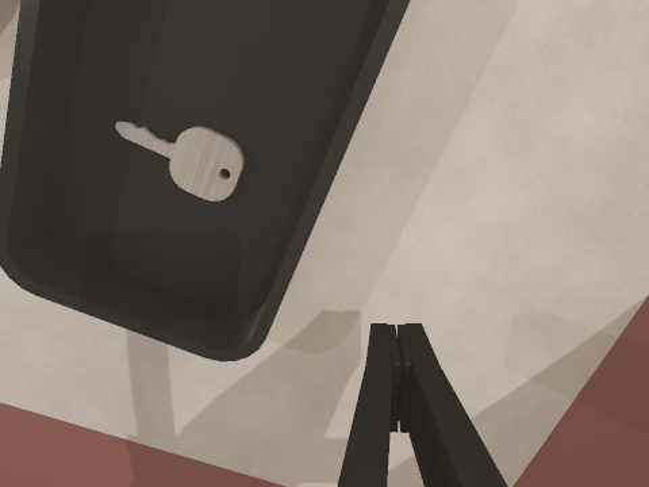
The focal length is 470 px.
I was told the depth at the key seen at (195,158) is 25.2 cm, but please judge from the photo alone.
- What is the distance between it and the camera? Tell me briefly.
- In camera coordinates, the key seen at (195,158) has a depth of 16.5 cm.
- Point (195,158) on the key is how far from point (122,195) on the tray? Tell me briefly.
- Point (122,195) on the tray and point (195,158) on the key are 3.4 cm apart.
